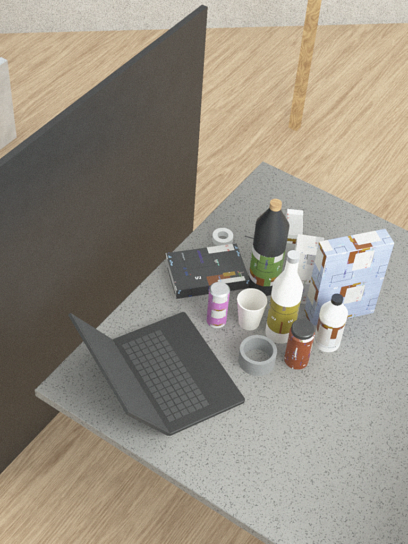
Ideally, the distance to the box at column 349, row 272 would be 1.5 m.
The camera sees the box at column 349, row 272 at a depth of 2.39 m.
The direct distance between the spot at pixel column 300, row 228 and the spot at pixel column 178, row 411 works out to 0.67 m.
